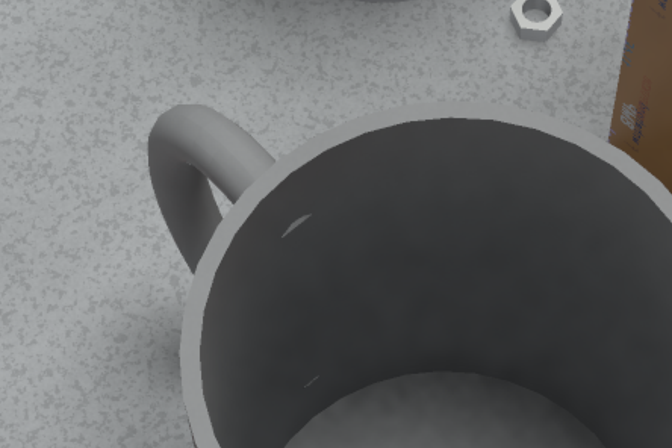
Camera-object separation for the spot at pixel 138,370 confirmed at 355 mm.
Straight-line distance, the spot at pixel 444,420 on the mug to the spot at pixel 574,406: 19 mm.
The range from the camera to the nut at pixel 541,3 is 378 mm.
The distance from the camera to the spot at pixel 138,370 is 355 mm.
